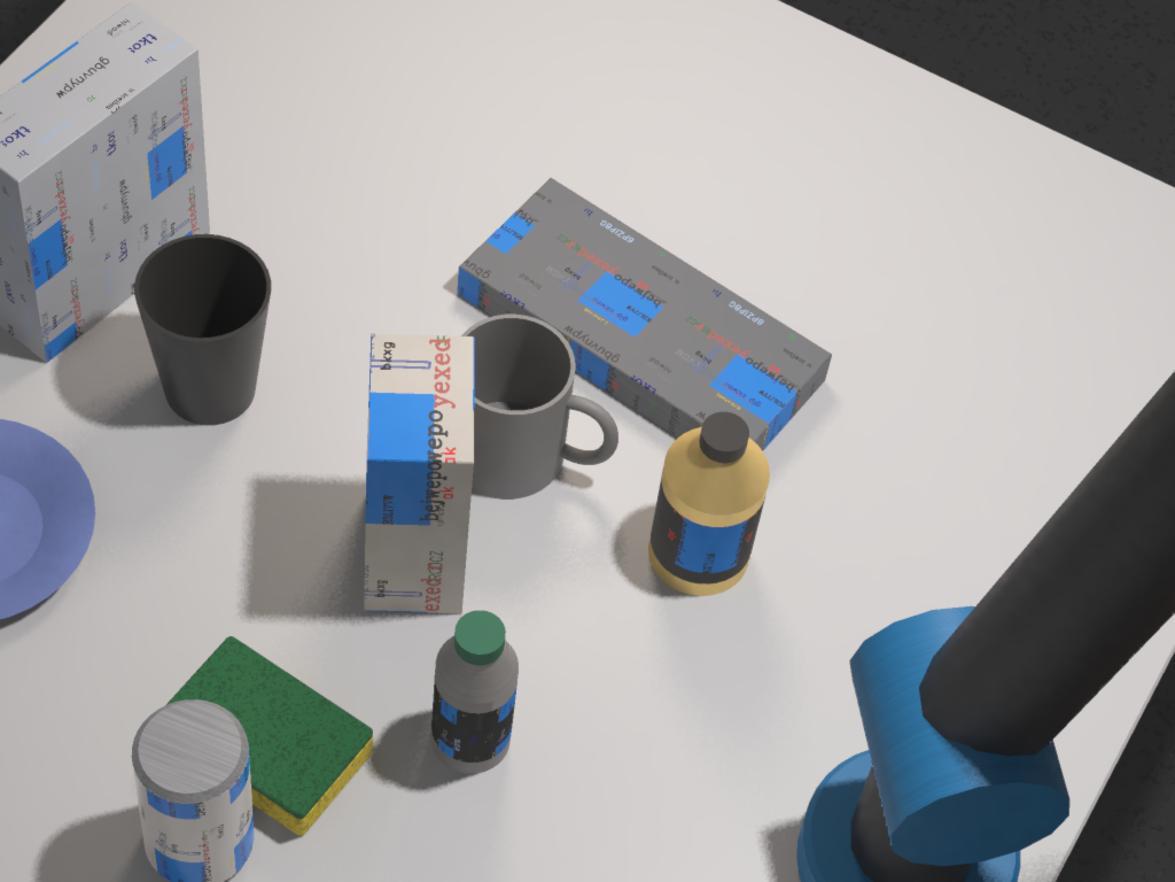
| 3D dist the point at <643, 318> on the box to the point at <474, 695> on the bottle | 0.36 m. |
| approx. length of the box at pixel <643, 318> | 0.25 m. |
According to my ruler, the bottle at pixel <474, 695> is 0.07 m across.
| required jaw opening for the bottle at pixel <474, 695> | 0.07 m. |
